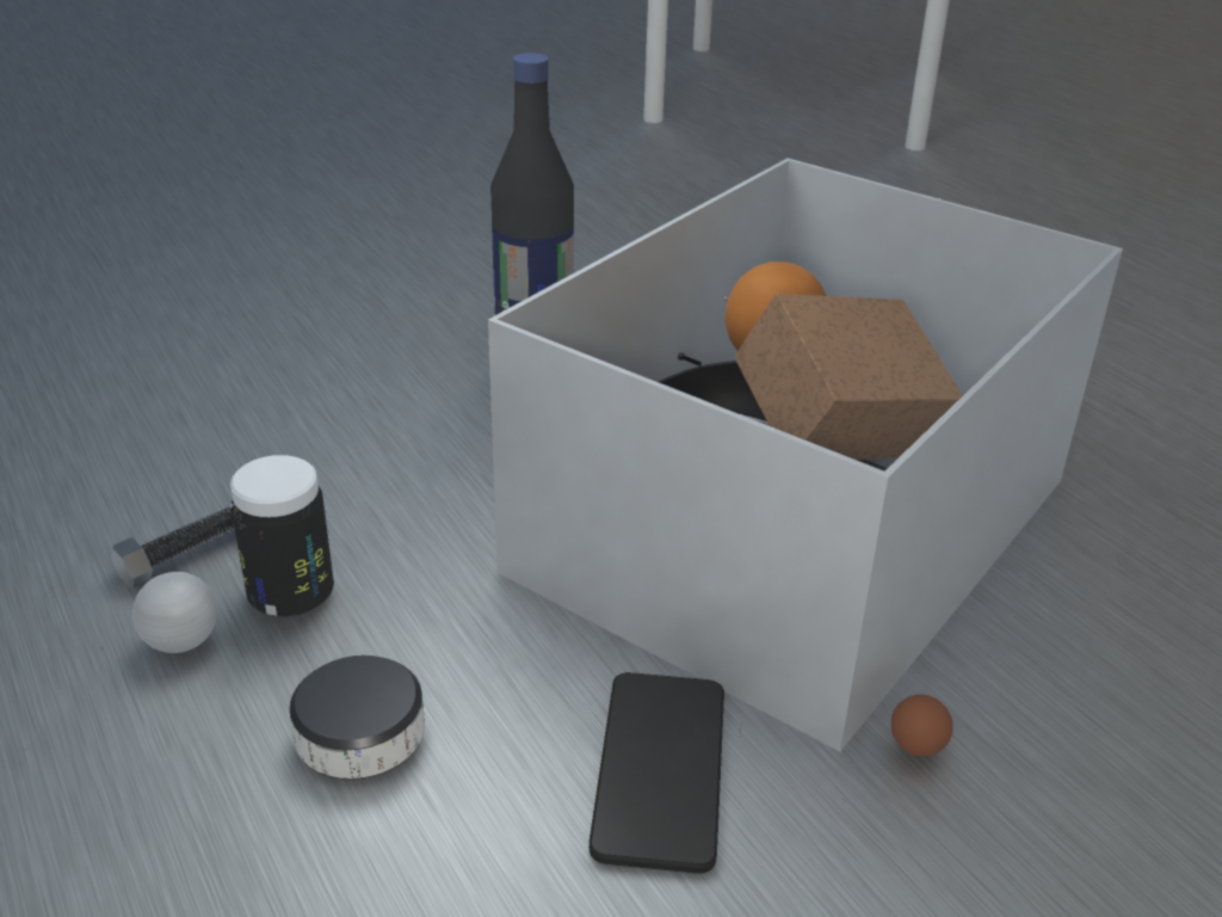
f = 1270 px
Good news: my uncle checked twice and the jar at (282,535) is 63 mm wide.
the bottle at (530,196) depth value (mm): 1127
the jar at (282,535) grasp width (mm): 63
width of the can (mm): 82
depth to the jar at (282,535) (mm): 893
